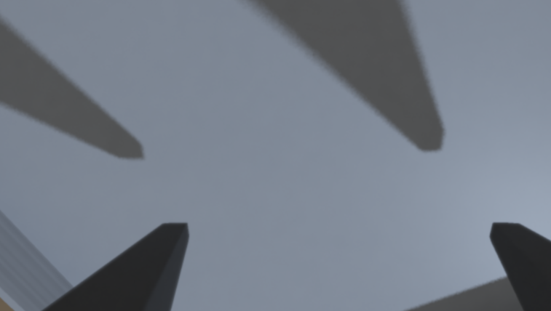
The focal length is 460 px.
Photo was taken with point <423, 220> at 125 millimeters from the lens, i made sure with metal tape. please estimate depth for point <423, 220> 125 millimeters
